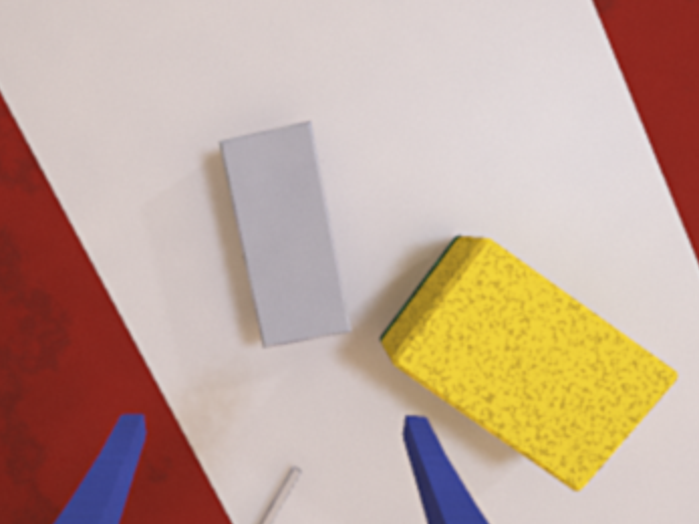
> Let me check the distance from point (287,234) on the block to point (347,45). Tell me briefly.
Looks like 8.3 cm.
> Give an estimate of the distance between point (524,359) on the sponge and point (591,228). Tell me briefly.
Looks like 7.2 cm.
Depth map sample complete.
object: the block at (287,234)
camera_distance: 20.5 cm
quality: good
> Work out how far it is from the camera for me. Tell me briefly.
Based on your figure, 20.5 cm.
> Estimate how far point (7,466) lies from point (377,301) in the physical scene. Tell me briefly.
It comes to 19.2 cm.
